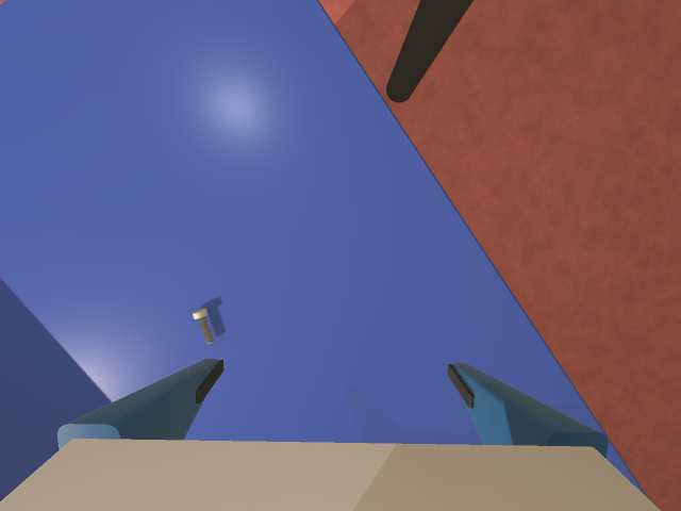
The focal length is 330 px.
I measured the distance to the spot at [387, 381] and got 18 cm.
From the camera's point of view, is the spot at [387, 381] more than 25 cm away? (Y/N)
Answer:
N
